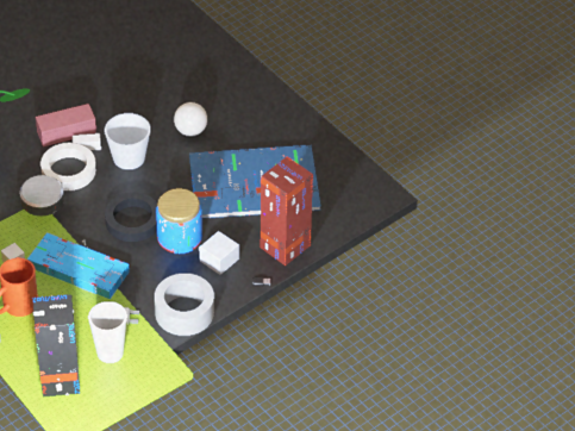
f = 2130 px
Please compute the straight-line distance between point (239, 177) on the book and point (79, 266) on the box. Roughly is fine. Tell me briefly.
My estimate is 0.4 m.
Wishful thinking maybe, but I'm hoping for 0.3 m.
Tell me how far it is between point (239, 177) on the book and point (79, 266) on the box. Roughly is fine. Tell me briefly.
Somewhere around 0.4 m.
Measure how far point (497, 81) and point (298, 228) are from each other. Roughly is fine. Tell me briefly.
About 1.5 m, straight-line.
